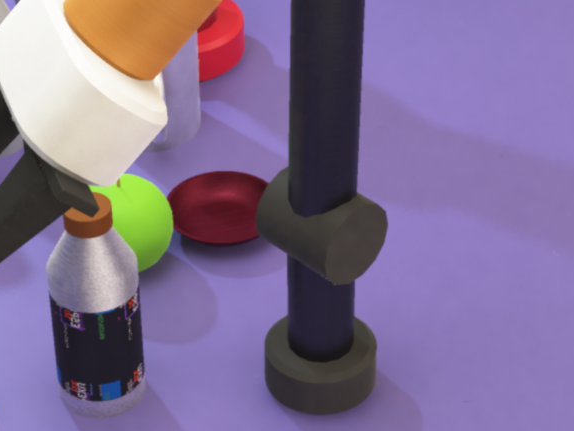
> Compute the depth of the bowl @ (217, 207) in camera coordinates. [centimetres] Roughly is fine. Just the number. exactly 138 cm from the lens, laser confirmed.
138
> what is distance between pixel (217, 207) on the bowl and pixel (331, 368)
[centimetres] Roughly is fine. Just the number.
22
